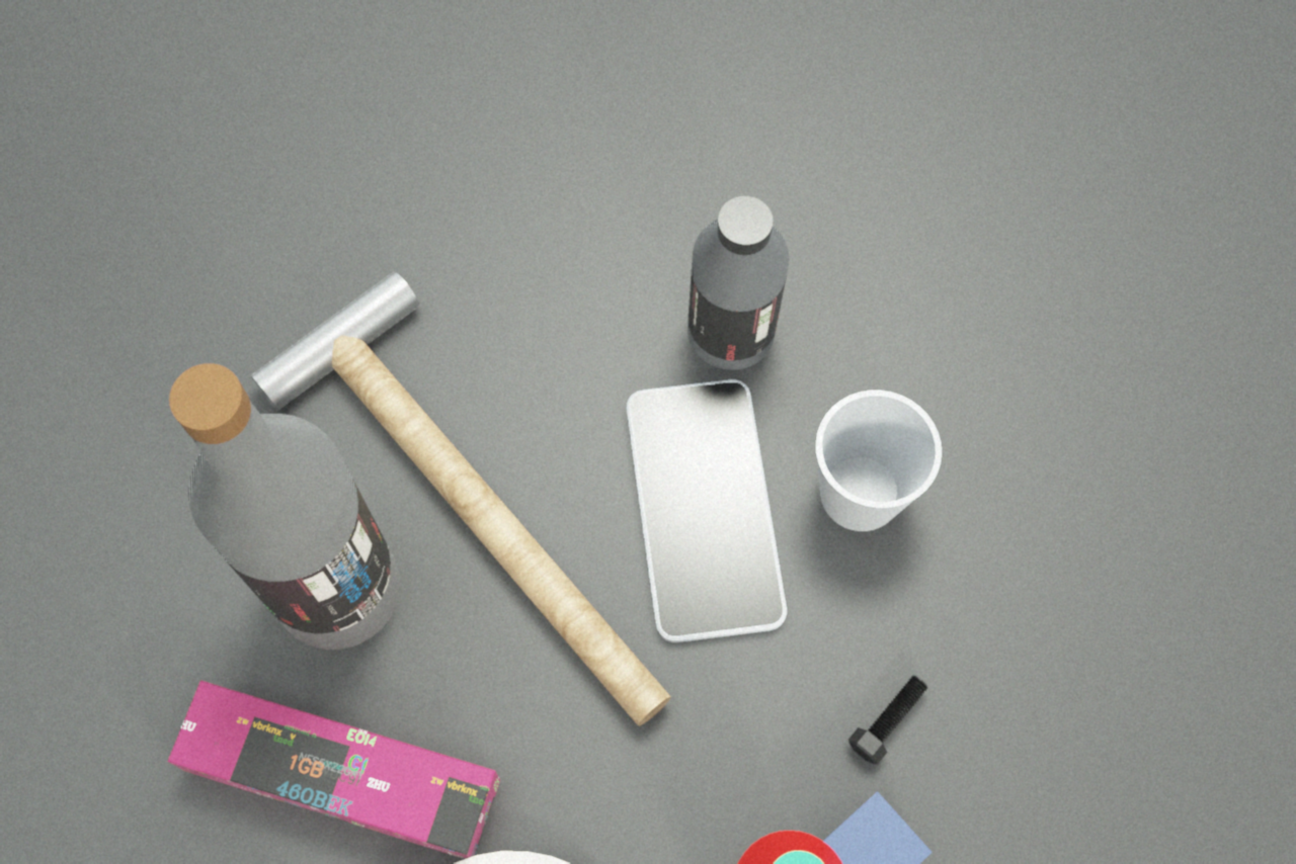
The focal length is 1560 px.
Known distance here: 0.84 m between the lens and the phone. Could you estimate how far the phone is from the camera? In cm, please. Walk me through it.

Distance = 84.0 cm (from the question)
So the depth is 84.0 cm.
